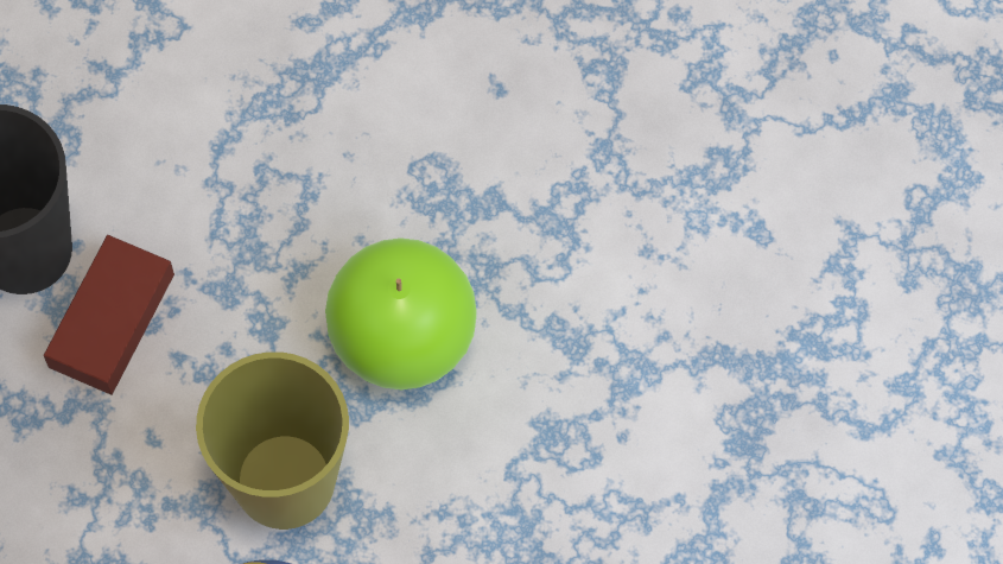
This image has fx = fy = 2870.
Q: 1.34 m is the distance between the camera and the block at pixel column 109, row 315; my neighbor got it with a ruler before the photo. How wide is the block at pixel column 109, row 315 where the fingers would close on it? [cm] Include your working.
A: Depth = 134.0 cm (your figure)
Endpoints: (74, 296), (144, 332)
Size in pixels = sqrt((144 - 74)^2 + (332 - 296)^2) = 79 px
Physical size = depth * size in pixels / focal length = 134.0 * 79 / 2870 = 3.7 cm
